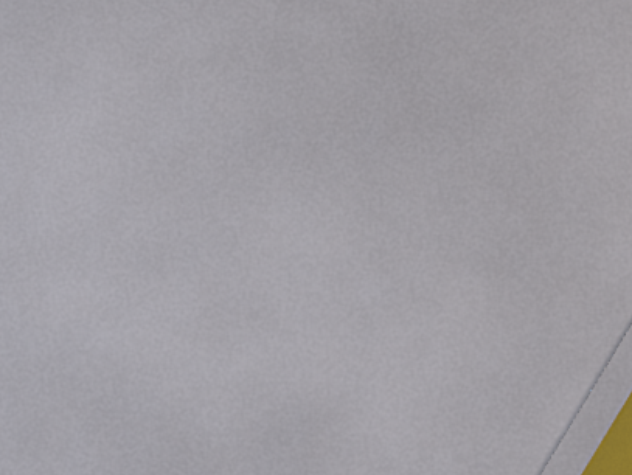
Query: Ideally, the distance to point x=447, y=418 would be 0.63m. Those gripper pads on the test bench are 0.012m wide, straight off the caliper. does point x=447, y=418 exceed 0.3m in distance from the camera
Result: Yes.
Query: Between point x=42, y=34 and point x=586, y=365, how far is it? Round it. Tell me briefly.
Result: Approximately 0.11m.
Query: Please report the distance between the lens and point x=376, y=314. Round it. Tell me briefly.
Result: Maybe 0.47m.
